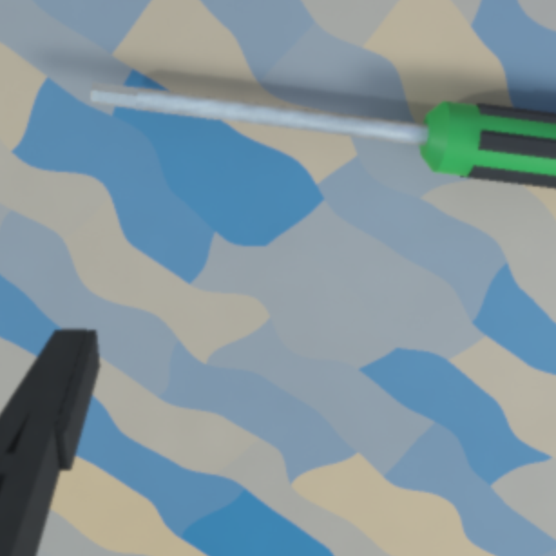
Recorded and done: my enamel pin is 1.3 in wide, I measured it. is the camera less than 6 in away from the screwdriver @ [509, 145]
no

